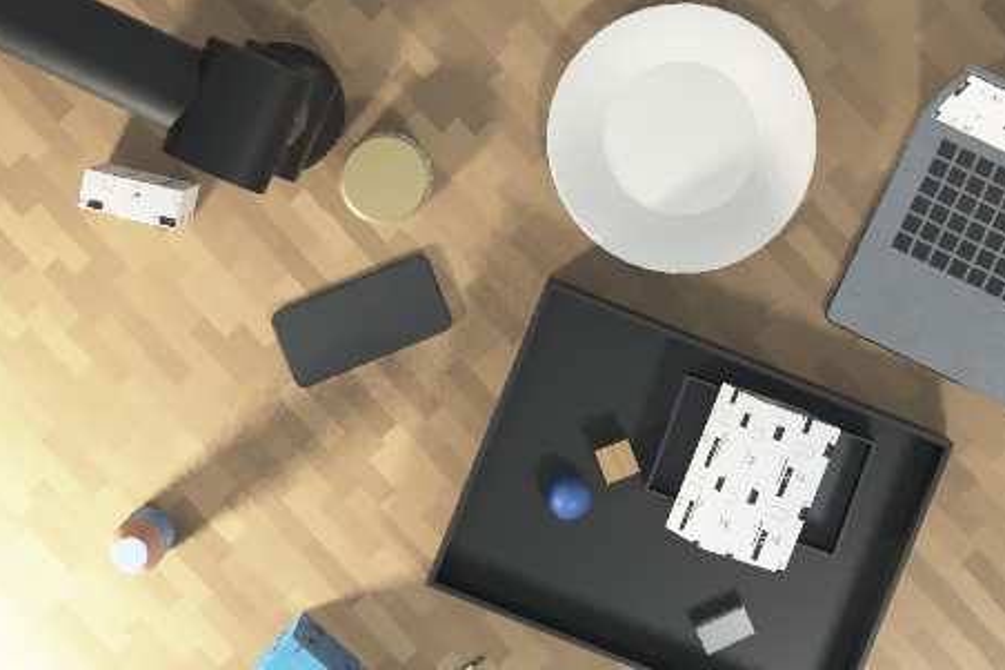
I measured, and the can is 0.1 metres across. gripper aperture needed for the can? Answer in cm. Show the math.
Actual span = 10.0 cm (your figure)
So the width is 10.0 cm.
